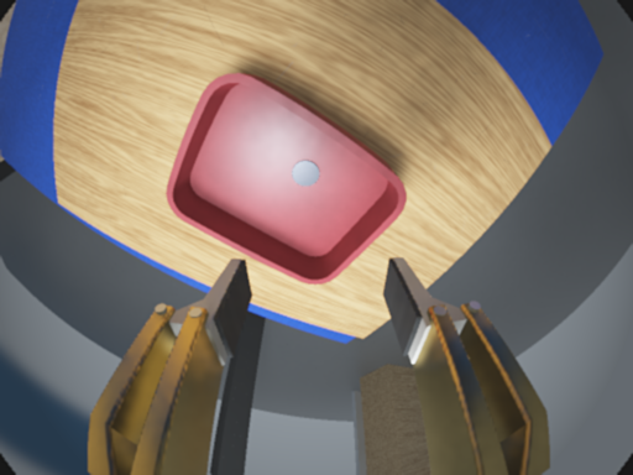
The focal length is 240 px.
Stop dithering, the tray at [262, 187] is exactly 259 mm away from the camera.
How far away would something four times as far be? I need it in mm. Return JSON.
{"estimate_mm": 1036}
